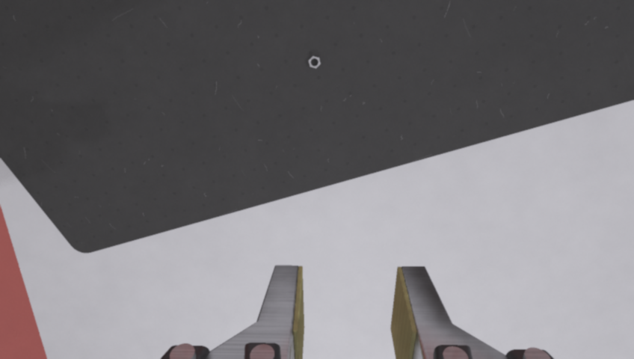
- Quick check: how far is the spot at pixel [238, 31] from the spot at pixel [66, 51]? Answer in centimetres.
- 15.7 cm
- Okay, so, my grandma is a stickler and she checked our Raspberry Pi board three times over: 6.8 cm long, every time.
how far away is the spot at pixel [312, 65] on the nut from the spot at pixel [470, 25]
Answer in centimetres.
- 14 cm
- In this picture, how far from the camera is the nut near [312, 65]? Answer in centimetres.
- 36.2 cm
